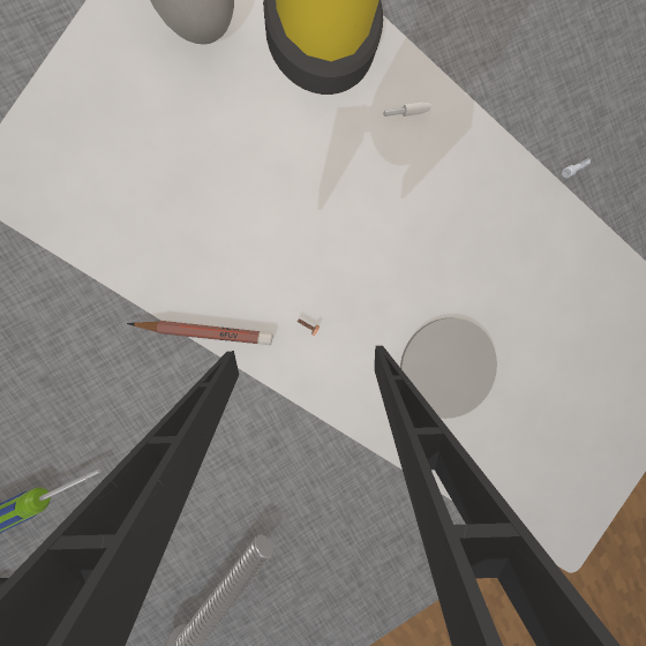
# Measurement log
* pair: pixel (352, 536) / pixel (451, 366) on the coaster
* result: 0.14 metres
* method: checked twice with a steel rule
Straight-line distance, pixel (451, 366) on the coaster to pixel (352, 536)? 0.14 metres
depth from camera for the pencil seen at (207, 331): 0.156 metres
